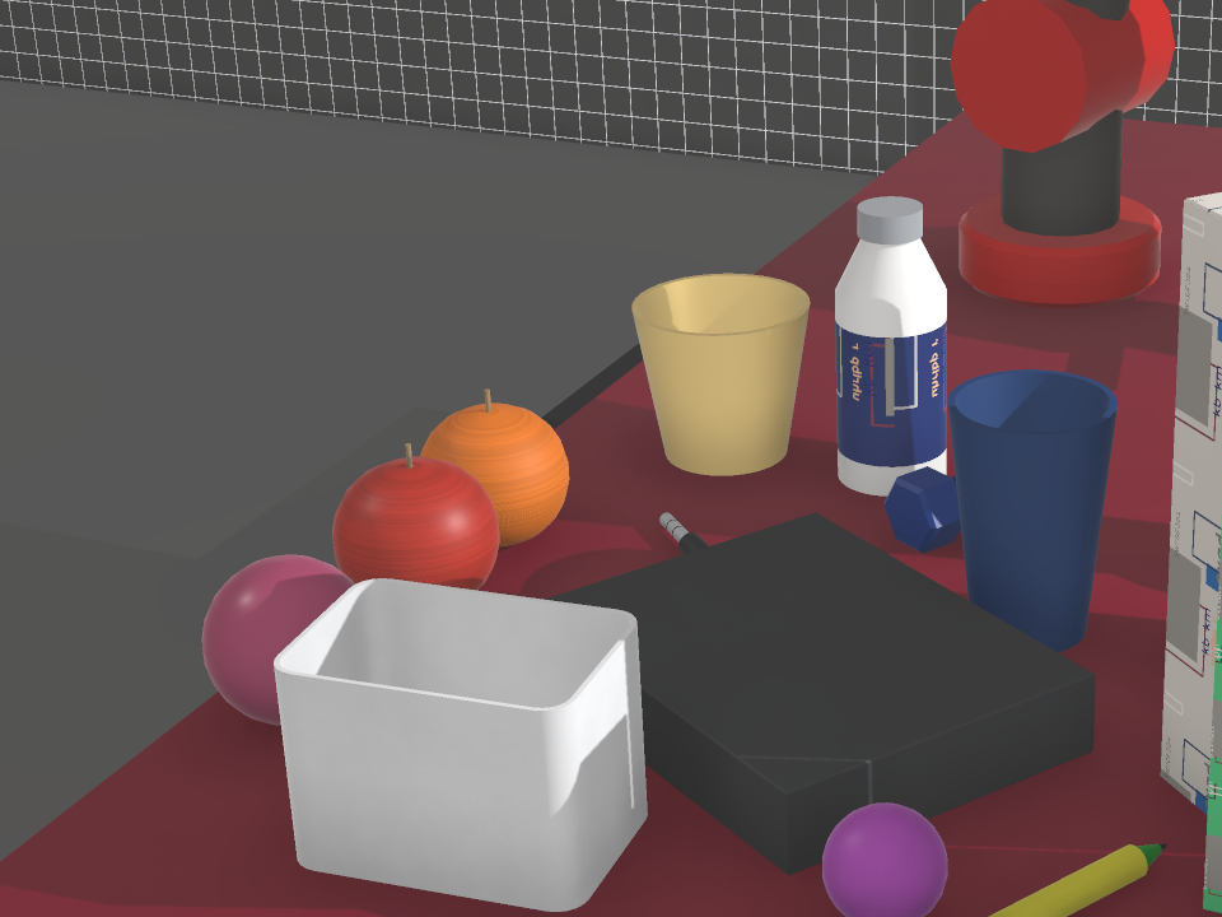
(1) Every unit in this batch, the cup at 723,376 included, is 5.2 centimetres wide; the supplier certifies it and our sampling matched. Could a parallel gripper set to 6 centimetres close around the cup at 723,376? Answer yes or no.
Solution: yes
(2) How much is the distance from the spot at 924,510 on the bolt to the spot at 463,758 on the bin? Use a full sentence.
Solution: A string stretched from the spot at 924,510 on the bolt to the spot at 463,758 on the bin would measure 22.9 centimetres.
